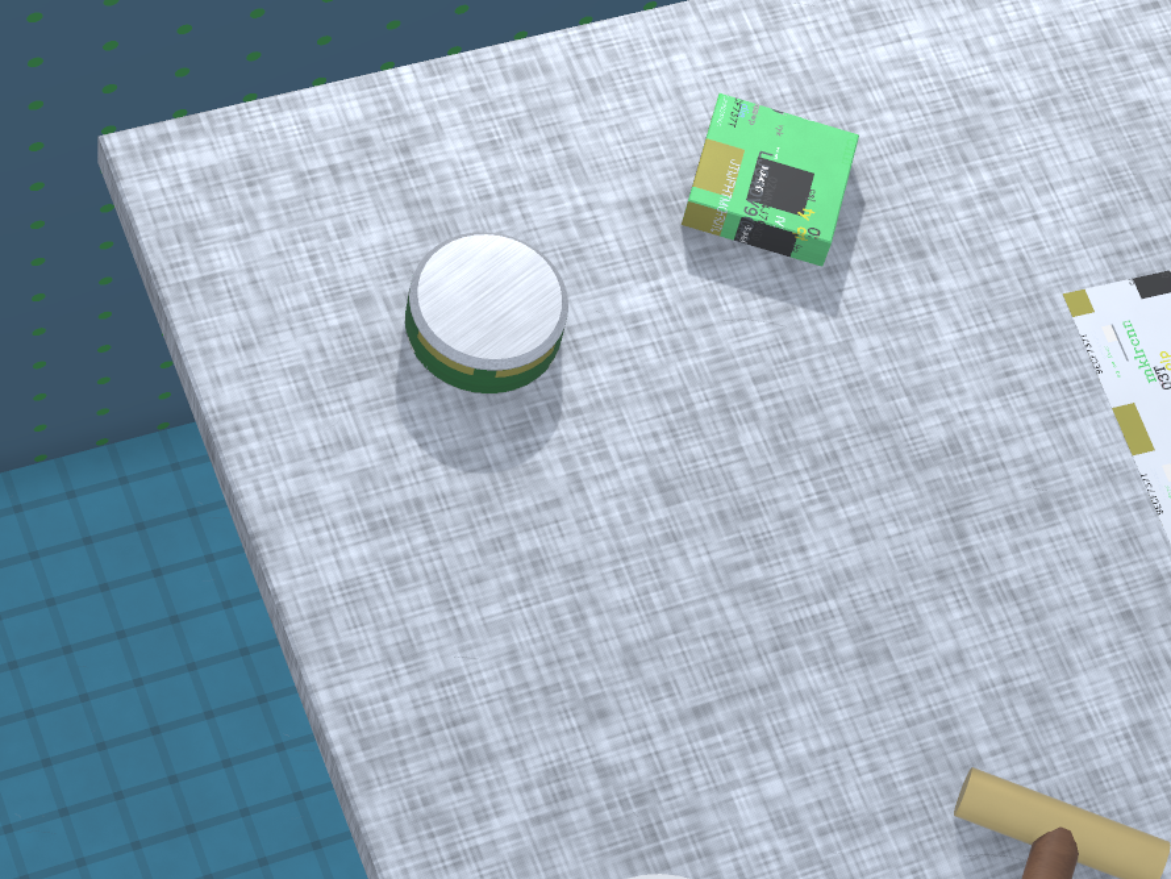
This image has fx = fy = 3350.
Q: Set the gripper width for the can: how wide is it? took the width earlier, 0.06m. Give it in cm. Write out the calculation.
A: Actual size ≈ 6.0 cm (your figure)
So the width is 6.0 cm.
